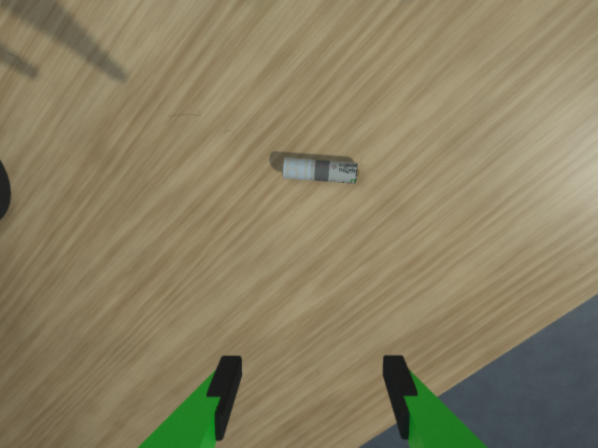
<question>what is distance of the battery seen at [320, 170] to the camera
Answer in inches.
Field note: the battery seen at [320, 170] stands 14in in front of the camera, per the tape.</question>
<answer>14in</answer>
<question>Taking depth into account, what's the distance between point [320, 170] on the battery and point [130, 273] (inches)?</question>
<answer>8.6in</answer>
